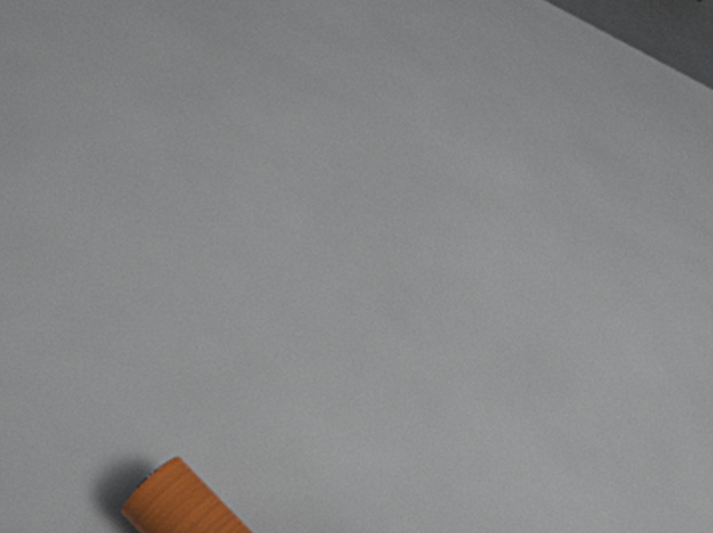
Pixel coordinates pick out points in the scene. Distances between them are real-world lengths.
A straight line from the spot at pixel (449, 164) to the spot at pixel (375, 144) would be 3.7 cm long.
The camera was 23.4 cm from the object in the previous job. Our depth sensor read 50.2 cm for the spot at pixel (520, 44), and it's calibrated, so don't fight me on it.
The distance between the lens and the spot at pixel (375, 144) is 36.7 cm.
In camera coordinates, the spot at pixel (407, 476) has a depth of 25.7 cm.
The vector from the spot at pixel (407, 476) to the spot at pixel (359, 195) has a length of 12.2 cm.
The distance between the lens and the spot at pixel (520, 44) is 50.2 cm.
